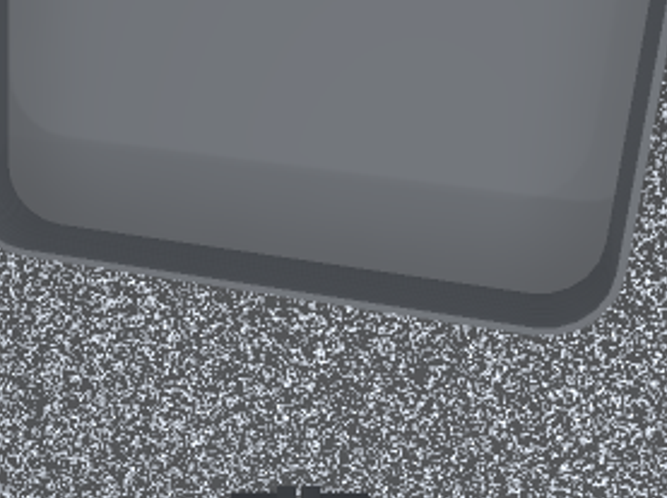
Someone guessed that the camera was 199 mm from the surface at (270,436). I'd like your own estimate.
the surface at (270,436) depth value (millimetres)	451
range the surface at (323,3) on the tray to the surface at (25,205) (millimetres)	161
